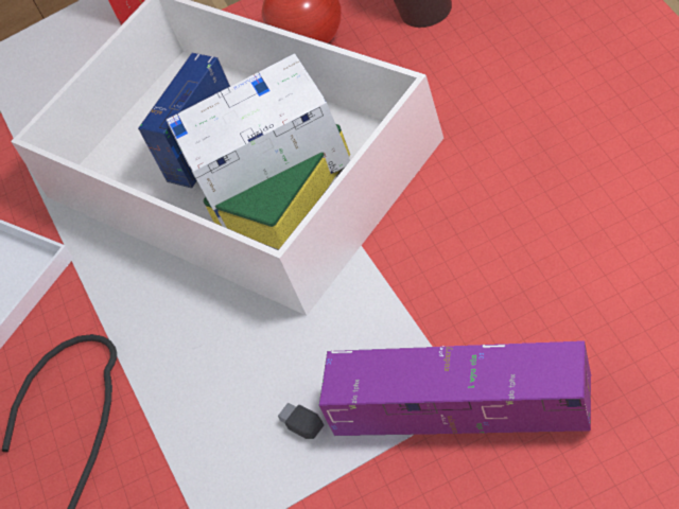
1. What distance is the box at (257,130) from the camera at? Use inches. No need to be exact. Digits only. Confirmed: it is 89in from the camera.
89
